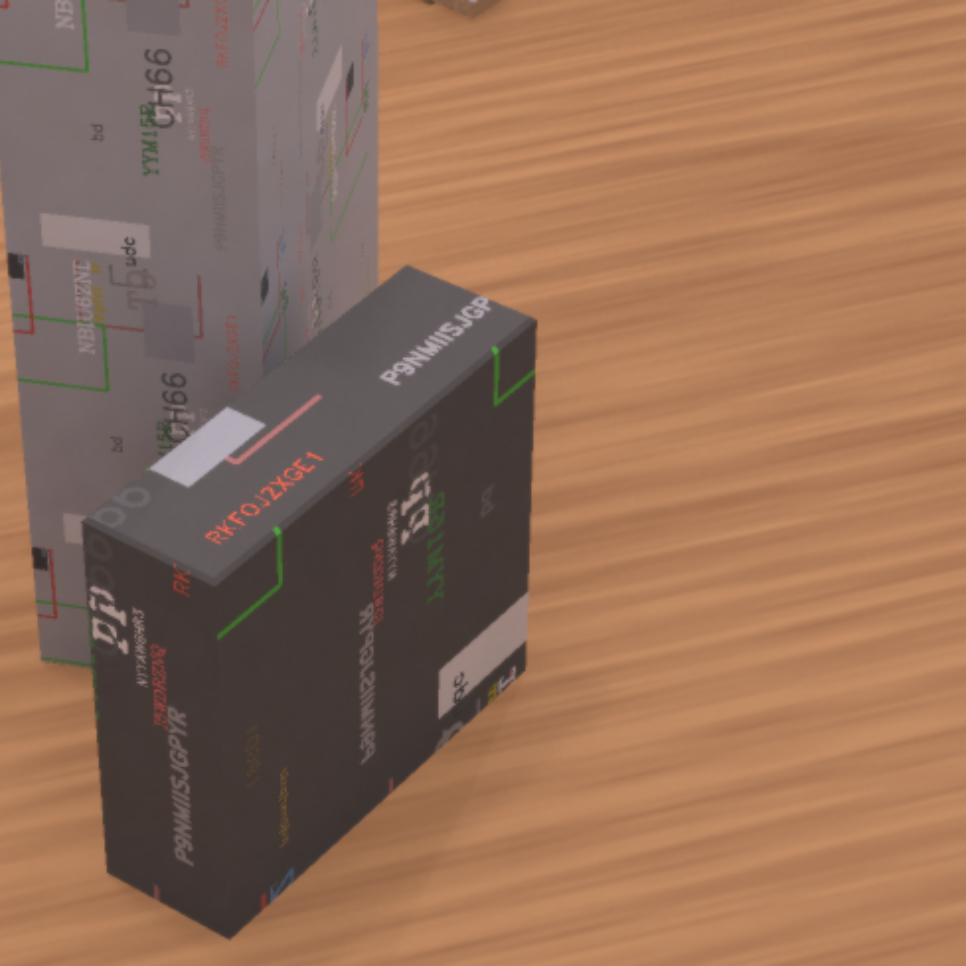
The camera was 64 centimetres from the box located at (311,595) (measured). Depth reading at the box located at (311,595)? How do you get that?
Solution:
Depth = 64.0 cm (your figure)
There's nothing to calculate: the depth is 64.0 cm.
